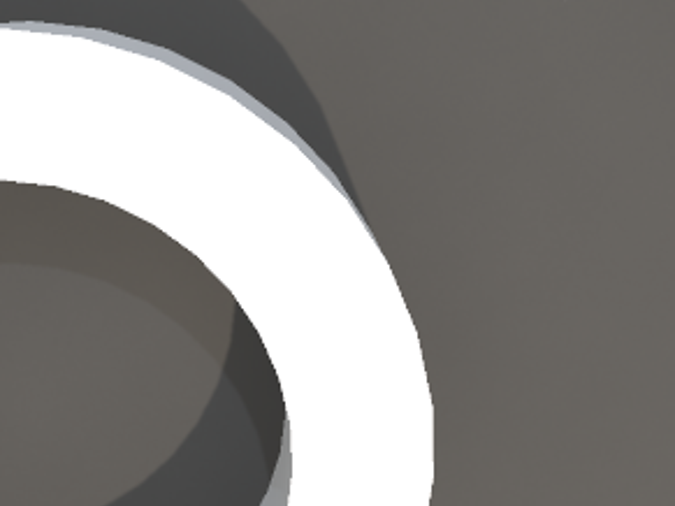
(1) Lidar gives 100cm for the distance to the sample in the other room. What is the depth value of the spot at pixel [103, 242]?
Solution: 18.6cm.
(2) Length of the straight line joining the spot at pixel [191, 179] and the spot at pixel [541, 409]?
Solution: 6.9cm.
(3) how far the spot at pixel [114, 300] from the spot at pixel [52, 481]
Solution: 3.1cm.
